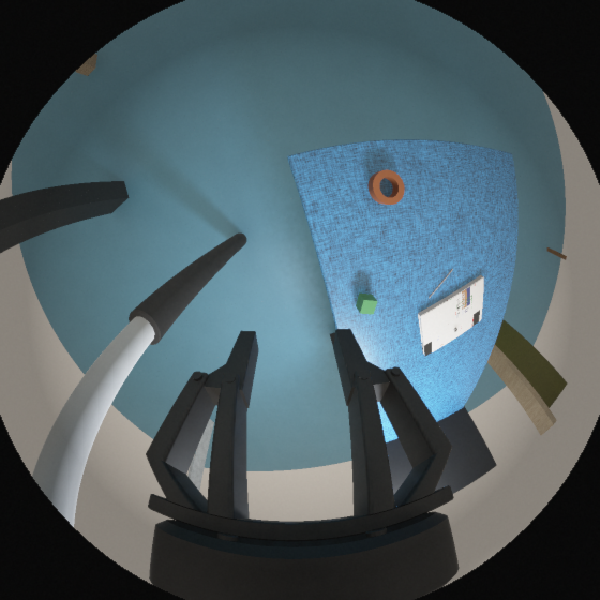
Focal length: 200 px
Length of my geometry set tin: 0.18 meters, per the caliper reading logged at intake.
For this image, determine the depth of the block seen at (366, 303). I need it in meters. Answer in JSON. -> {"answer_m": 0.314}
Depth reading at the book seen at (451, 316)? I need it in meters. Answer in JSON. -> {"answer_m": 0.358}
